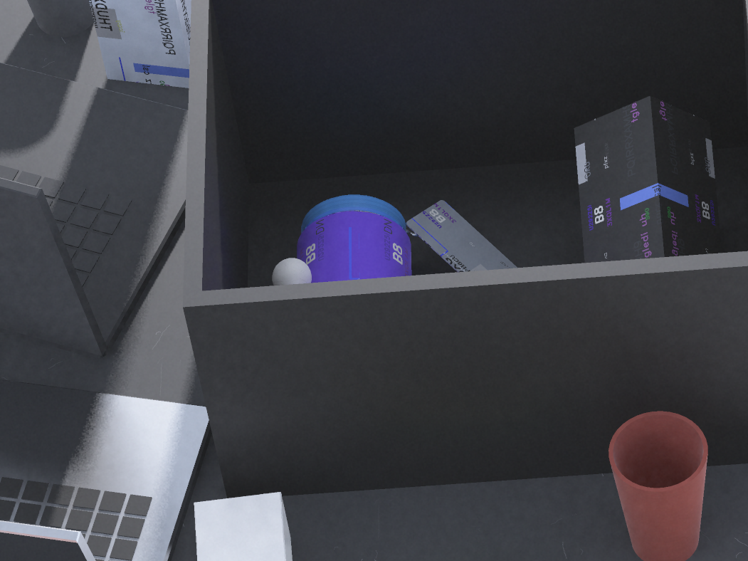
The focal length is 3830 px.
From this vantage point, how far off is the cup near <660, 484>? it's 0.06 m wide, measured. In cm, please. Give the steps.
True size = 6.0 cm (given)
Edge pixels: (620, 499), (704, 477)
Apparent size = √((704 − 620)² + (499 − 477)²) = 87 px
Depth = focal length × true size ÷ apparent size = 3830 × 6.0 ÷ 87 = 264.1 cm
